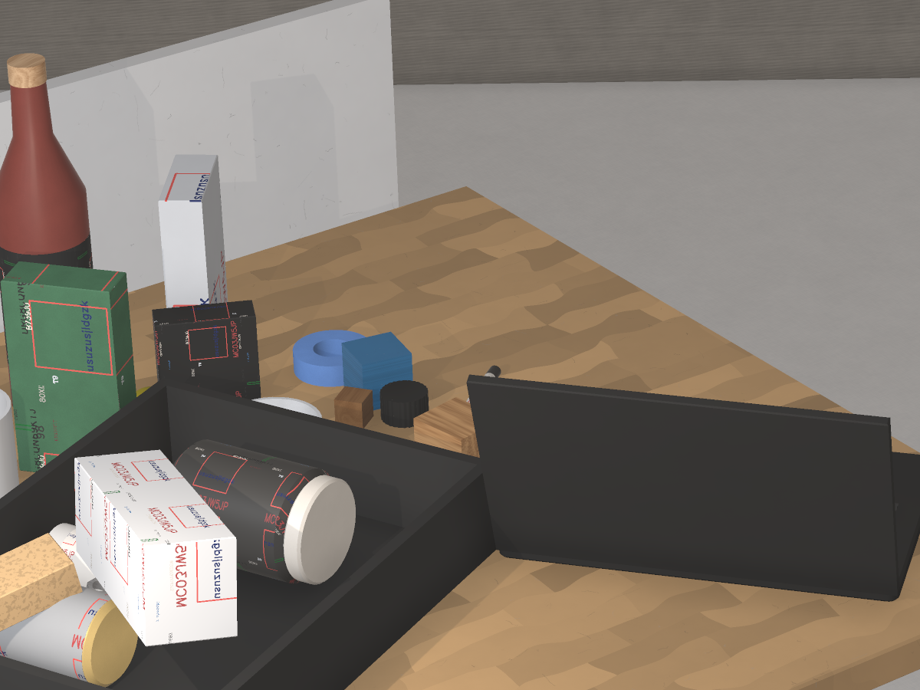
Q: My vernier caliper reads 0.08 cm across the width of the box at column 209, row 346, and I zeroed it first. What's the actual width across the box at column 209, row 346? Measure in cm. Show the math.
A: 0.08 cm can't be right, so I'll go by the picture.
Distance ≈ 291.3 cm
Edge pixels: (155, 357), (258, 349)
Apparent size = √((258 - 155)² + (357 - 349)²) = 103 px
Focal length ≈ 3590 px
Actual size = distance × apparent size / focal length = 291.3 × 103 / 3590 = 8.4 cm
